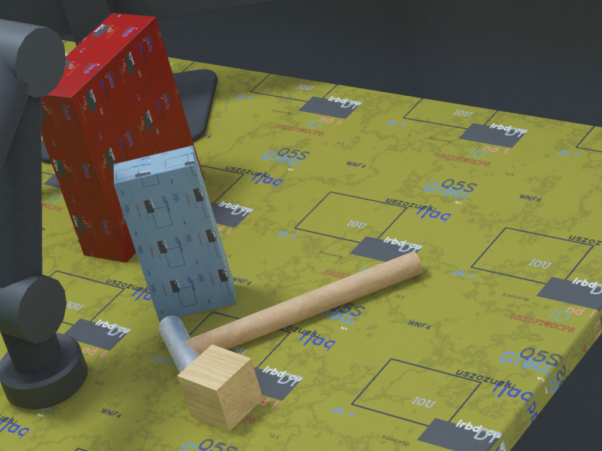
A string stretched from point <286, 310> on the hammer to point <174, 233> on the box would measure 0.5 ft.
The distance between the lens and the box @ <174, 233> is 6.6 ft.
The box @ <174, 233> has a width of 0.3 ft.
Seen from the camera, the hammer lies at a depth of 6.6 ft.
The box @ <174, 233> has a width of 0.3 ft.
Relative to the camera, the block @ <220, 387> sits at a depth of 6.2 ft.
